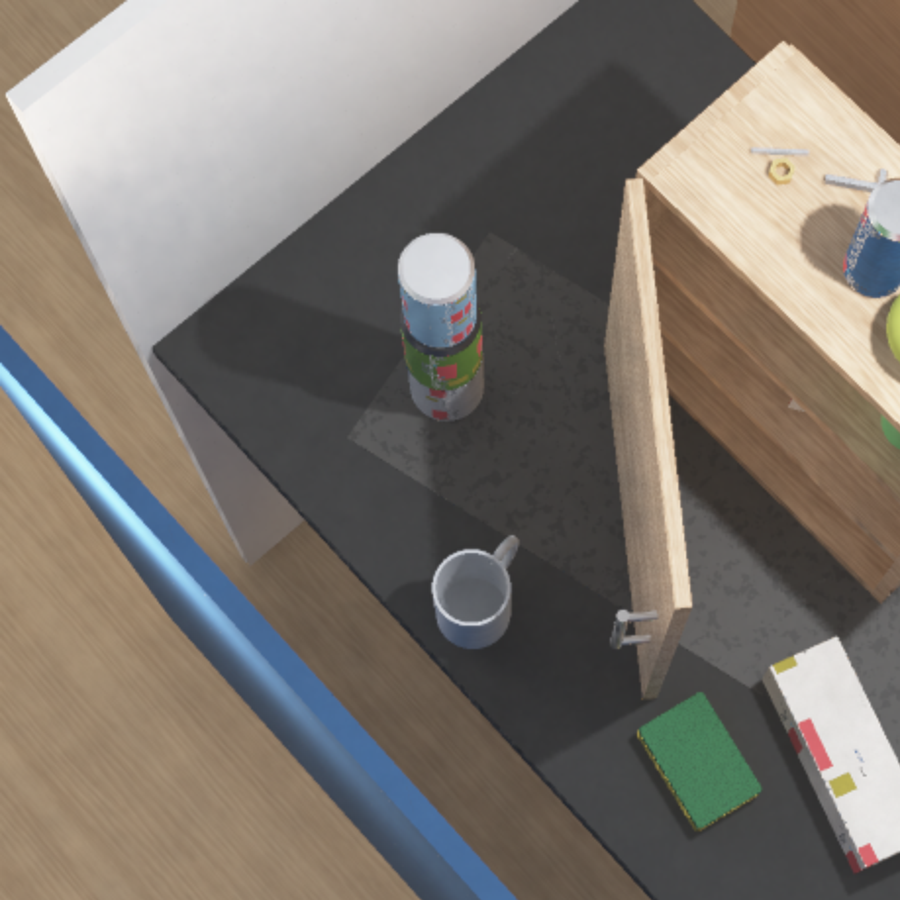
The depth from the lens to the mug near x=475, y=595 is 2.15 metres.
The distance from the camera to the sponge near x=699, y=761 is 2.09 metres.
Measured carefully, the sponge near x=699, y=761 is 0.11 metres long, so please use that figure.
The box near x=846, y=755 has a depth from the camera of 2.07 metres.
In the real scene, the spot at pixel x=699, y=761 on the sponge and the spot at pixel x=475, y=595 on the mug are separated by 0.28 metres, point to point.
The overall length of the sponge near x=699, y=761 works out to 0.11 metres.
